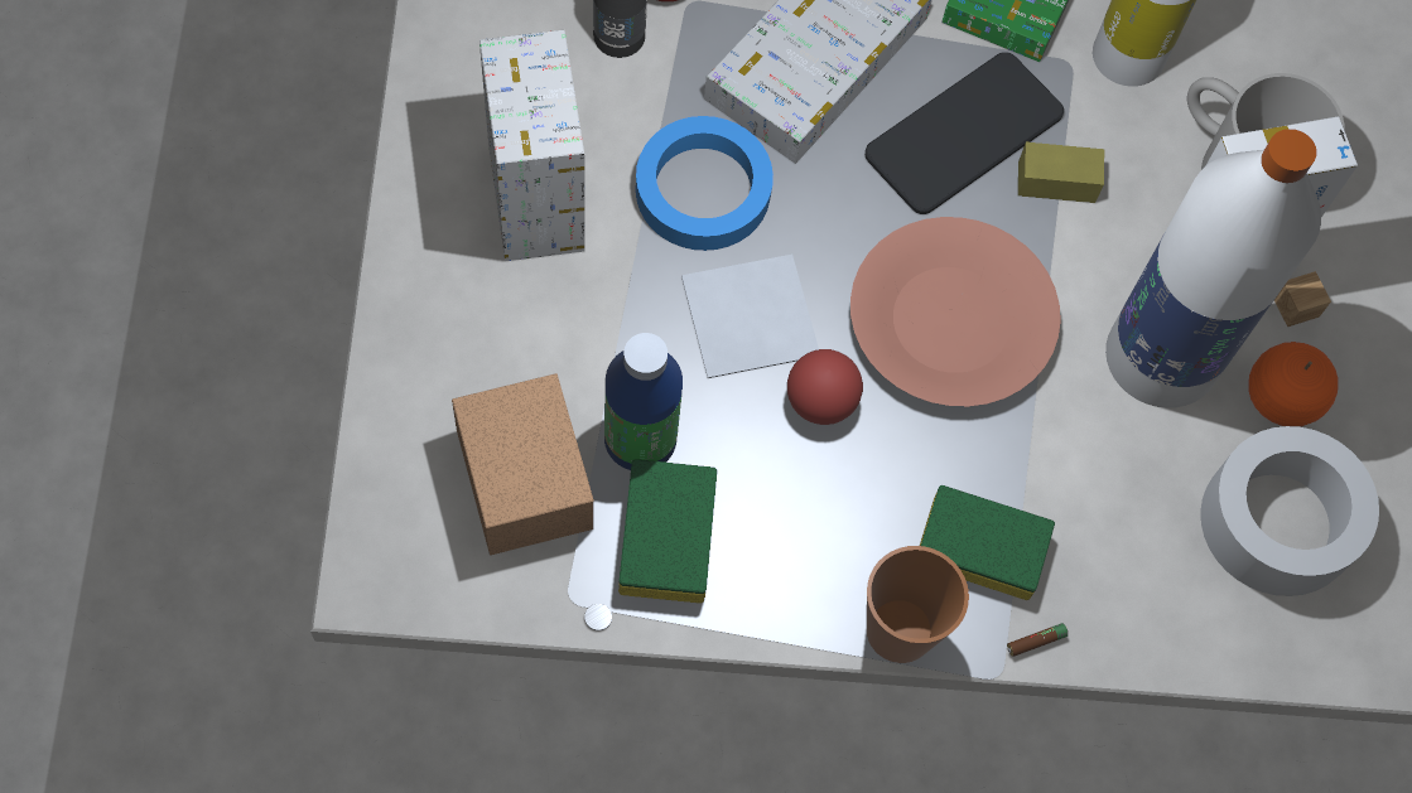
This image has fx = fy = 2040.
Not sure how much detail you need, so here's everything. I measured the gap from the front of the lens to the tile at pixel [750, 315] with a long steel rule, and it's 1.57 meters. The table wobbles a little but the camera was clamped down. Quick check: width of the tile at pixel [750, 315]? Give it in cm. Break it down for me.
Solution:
Depth = 157.0 cm (as stated)
Edge pixels: (694, 327), (805, 304)
Span in pixels = √((805 - 694)² + (327 - 304)²) = 113 px
Actual span = depth · span in pixels / focal length = 157.0 · 113 / 2040 = 8.7 cm
